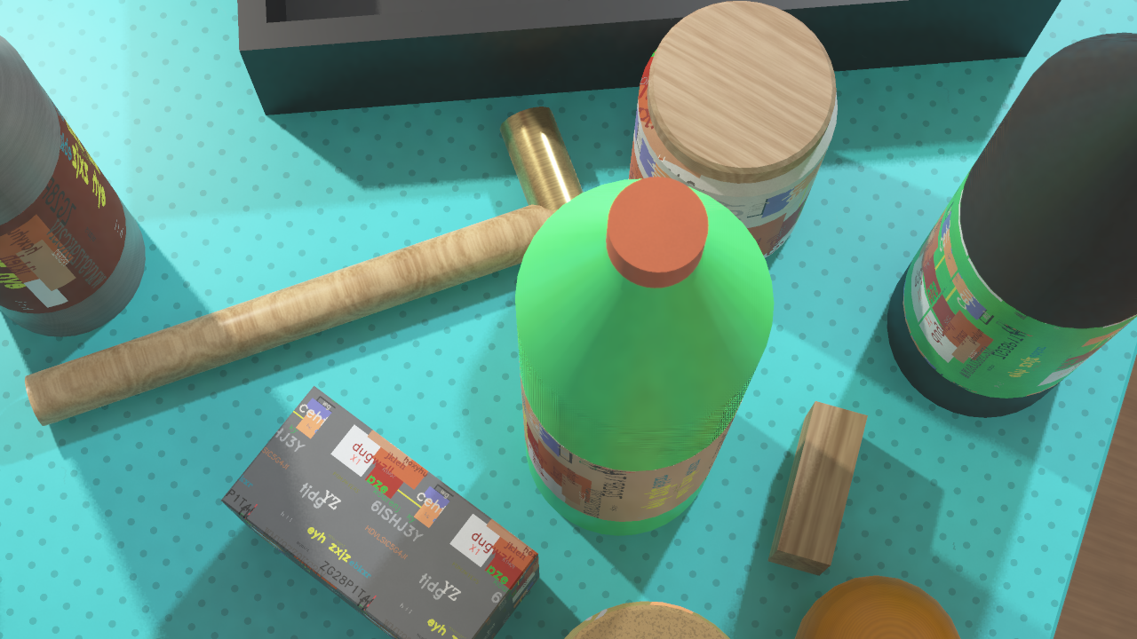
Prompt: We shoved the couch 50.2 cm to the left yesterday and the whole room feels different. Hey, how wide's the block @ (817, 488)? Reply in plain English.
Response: It's about 2.6 cm across.

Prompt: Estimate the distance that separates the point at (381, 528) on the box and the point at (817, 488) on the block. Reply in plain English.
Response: Close to 19.5 cm.

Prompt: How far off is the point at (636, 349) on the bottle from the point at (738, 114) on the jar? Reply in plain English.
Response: It's about 20 cm.

